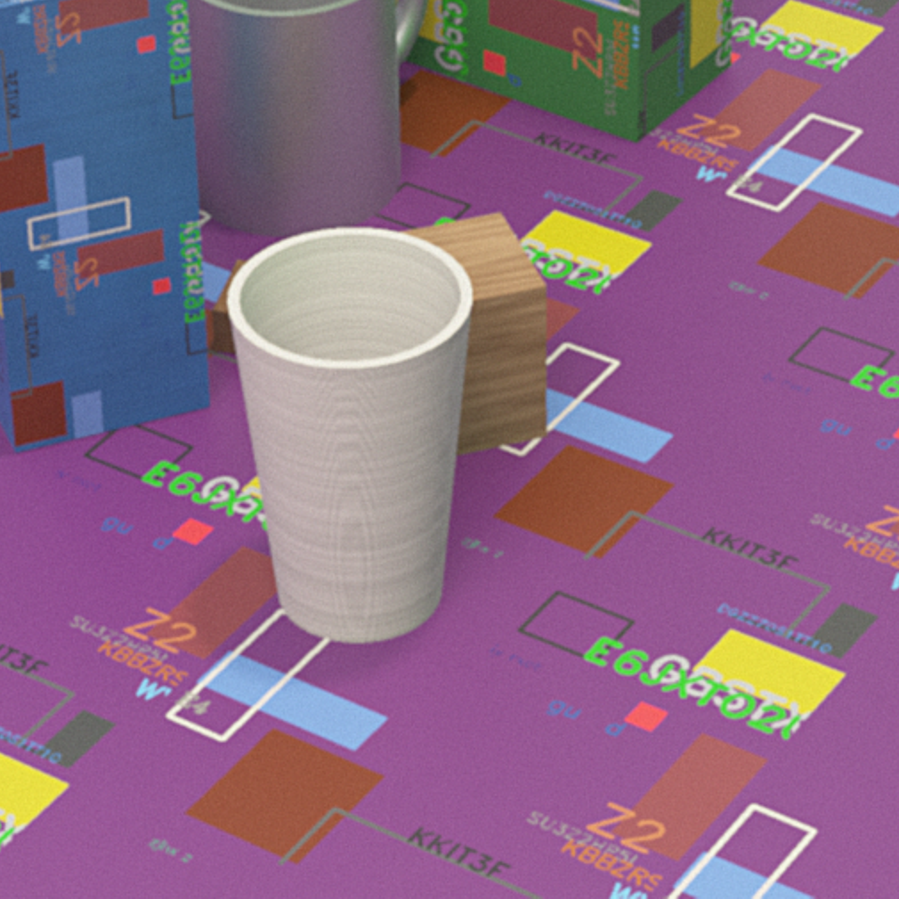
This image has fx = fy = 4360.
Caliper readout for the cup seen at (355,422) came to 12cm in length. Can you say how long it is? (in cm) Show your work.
Actual size = 12.0 cm (your figure)
So the length is 12.0 cm.
